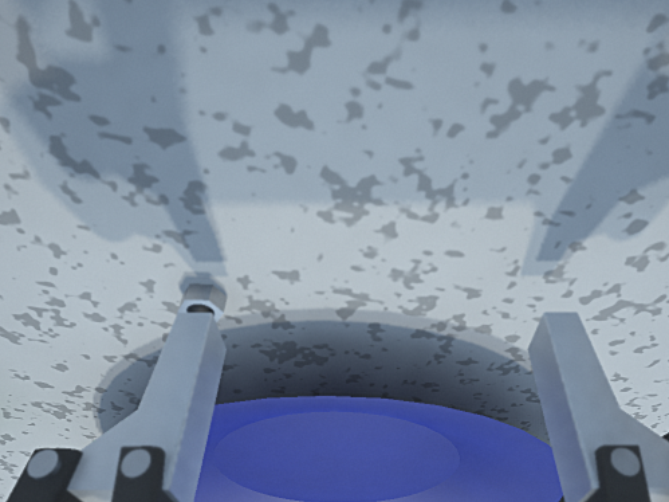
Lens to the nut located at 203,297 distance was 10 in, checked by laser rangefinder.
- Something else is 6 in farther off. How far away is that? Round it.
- 16 in
